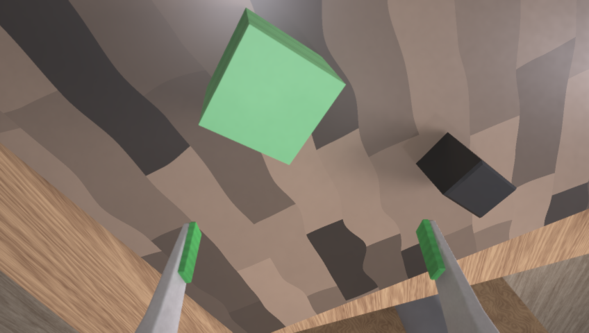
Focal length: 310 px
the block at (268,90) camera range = 10.7 cm
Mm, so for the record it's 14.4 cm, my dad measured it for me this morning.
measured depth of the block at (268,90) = 14.4 cm
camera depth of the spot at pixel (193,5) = 16.5 cm
